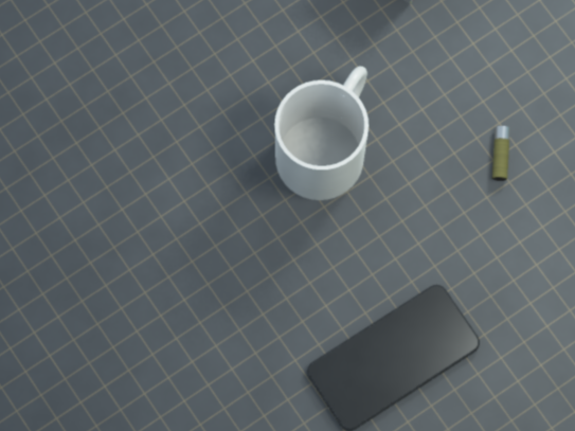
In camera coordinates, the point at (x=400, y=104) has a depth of 1.76 m.
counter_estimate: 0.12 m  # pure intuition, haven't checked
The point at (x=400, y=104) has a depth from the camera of 1.76 m.
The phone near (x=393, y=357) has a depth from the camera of 1.69 m.
